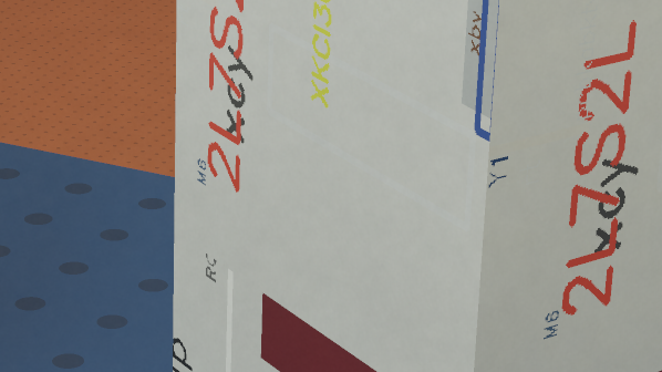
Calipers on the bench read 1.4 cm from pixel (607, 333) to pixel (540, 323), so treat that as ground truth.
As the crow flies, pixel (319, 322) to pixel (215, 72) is 4.3 cm.
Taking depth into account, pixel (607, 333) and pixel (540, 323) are 1.4 cm apart.
